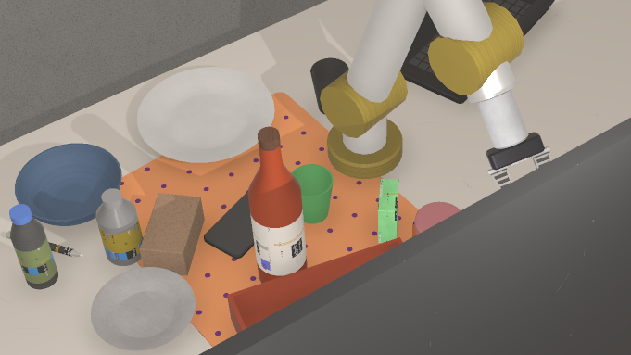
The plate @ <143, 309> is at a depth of 5.9 ft.
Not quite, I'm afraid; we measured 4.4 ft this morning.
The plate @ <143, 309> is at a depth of 4.4 ft.
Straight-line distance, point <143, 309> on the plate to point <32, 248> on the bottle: 0.4 ft.
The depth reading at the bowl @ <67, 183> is 4.8 ft.
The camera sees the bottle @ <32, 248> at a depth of 4.3 ft.
